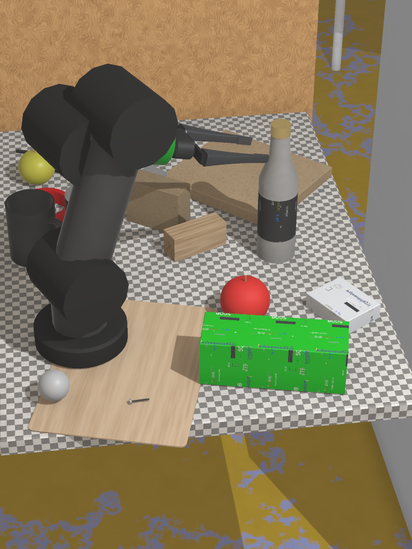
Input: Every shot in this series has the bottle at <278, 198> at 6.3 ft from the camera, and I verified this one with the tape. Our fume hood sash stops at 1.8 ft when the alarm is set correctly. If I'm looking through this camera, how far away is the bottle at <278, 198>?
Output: 6.3 ft
